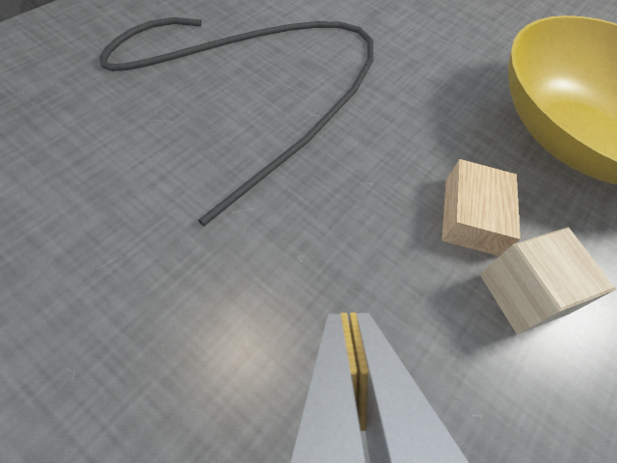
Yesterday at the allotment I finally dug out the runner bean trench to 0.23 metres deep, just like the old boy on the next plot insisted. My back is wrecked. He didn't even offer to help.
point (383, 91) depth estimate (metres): 0.363
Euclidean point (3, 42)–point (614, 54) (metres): 0.538
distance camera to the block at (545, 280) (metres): 0.228
